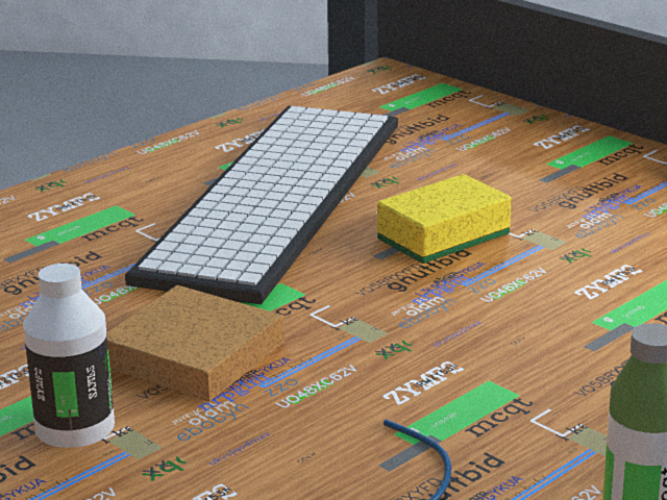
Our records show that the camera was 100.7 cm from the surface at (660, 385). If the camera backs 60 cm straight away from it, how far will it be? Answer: 160.7 cm.
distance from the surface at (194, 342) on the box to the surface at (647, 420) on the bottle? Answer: About 39.7 cm.
